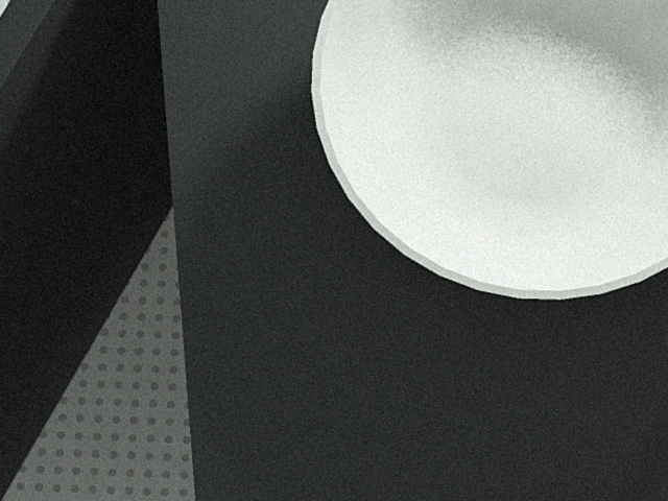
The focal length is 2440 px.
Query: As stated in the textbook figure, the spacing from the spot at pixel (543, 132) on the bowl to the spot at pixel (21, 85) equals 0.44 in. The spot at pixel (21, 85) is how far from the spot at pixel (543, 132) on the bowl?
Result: About 7.5 in, going by the photo. Is 0.44 in a typo?
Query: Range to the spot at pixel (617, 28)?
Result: About 33.9 in
